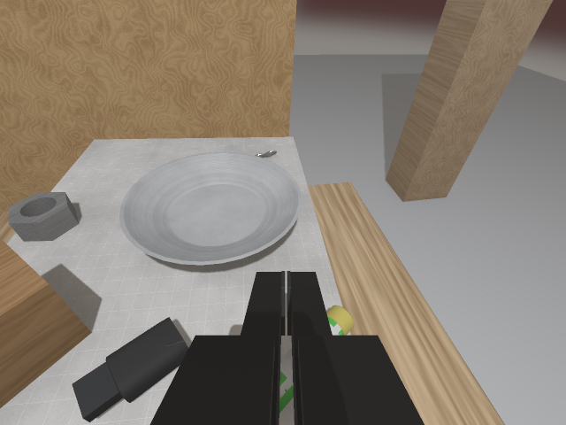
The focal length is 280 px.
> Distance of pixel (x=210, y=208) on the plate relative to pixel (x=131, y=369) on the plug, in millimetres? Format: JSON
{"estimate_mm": 144}
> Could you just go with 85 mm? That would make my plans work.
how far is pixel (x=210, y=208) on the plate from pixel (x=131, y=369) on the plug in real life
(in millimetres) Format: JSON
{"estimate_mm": 144}
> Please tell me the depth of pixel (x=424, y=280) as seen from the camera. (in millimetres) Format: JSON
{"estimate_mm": 1211}
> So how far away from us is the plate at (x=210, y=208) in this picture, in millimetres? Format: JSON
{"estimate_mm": 258}
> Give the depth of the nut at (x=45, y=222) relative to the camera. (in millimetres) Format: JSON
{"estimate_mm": 217}
